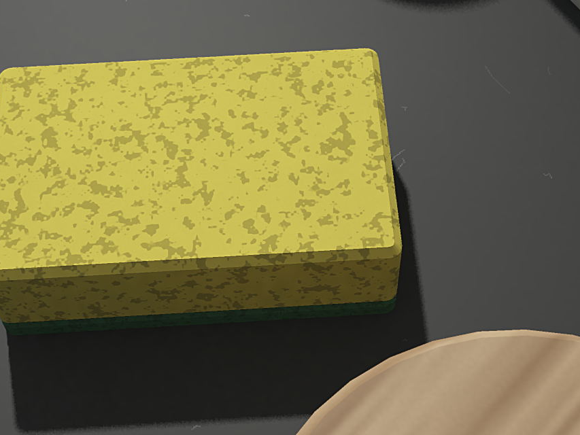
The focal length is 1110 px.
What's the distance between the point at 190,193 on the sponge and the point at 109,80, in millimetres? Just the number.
44
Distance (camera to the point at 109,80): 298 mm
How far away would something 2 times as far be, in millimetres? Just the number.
596
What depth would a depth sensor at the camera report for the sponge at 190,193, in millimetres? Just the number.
277
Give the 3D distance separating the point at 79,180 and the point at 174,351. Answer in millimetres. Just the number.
51
